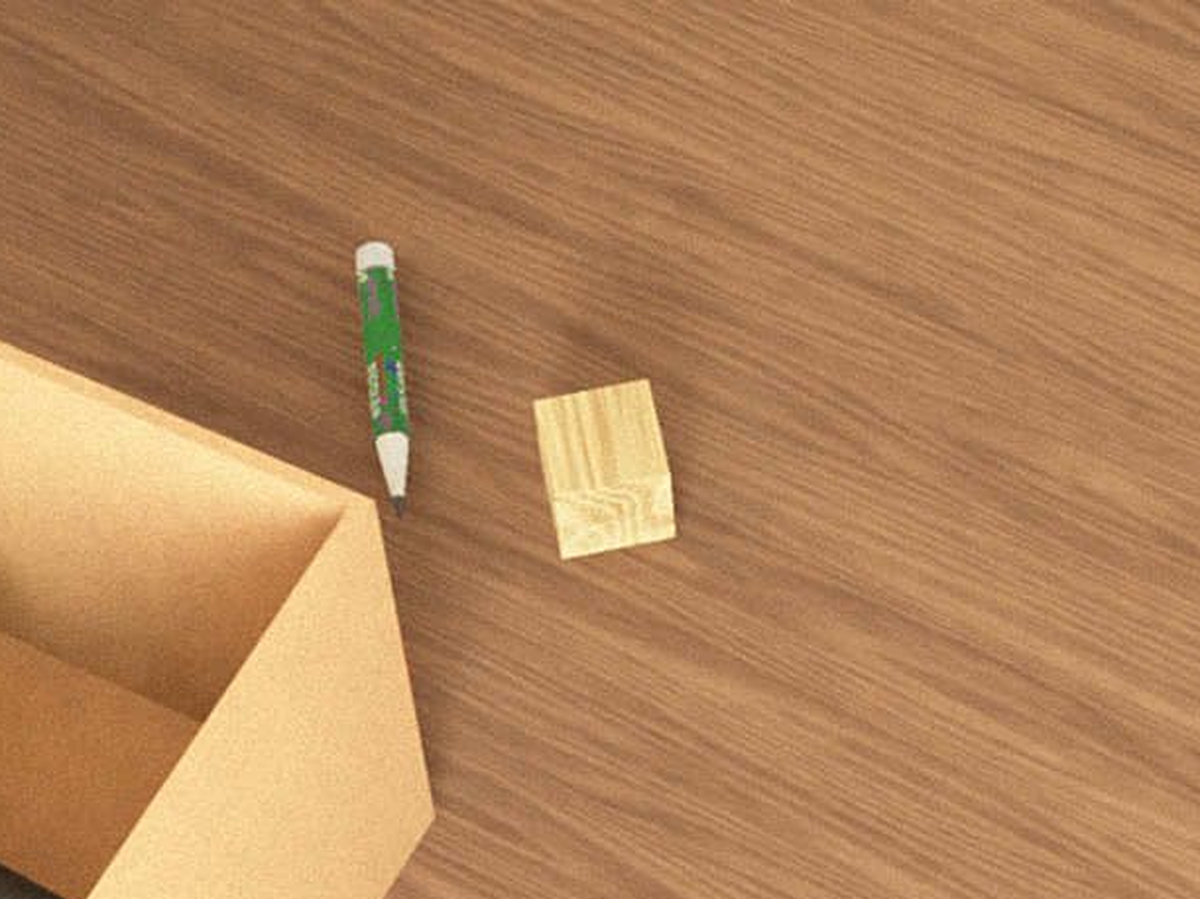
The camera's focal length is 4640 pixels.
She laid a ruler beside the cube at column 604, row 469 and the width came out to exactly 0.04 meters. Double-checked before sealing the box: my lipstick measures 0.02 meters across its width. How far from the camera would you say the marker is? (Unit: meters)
1.62

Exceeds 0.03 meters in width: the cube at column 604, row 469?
Yes

